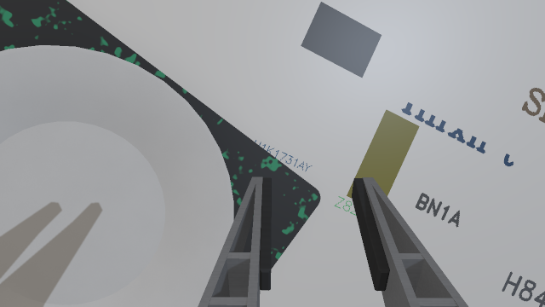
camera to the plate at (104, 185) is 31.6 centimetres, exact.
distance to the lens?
That's 31.6 centimetres.
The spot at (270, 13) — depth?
The depth is 33.5 centimetres.
